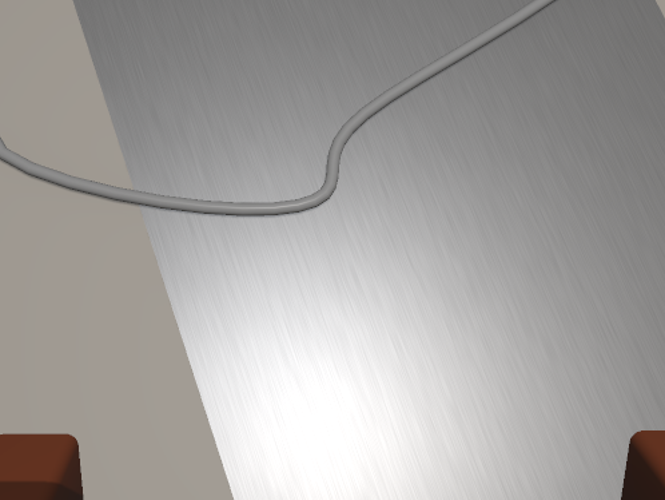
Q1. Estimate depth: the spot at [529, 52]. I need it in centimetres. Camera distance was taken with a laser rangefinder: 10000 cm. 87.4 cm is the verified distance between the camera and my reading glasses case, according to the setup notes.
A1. That 10000 cm doesn't fit this picture. I'd estimate 38.9 cm.

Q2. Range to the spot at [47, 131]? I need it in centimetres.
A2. 36.4 cm

